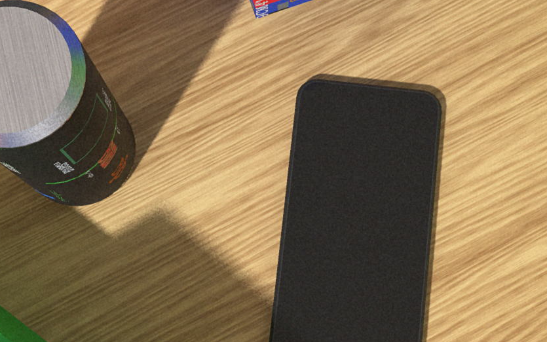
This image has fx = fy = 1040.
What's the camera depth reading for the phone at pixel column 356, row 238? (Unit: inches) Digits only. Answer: 18.6
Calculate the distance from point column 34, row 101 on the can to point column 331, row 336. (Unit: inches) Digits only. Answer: 7.1
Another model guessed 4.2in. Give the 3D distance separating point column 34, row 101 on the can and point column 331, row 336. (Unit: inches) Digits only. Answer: 7.1
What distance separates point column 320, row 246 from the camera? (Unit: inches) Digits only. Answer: 18.6
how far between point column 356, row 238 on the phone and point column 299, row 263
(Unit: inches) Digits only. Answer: 1.1
